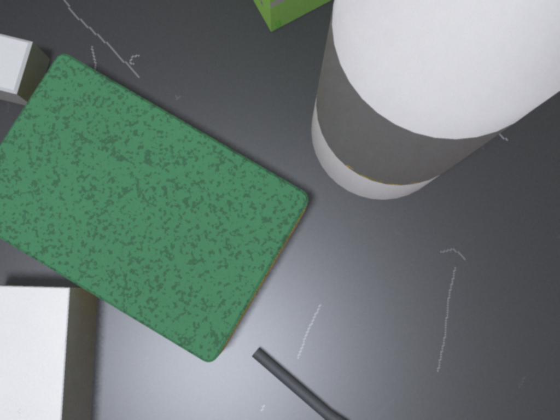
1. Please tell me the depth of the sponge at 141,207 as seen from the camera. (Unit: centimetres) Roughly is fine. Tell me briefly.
About 25 cm from the camera.
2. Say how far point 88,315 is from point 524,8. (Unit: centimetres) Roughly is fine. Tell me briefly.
Roughly 20 cm.
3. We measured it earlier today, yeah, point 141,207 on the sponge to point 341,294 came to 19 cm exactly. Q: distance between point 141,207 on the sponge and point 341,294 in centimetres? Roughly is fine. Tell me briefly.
19 cm
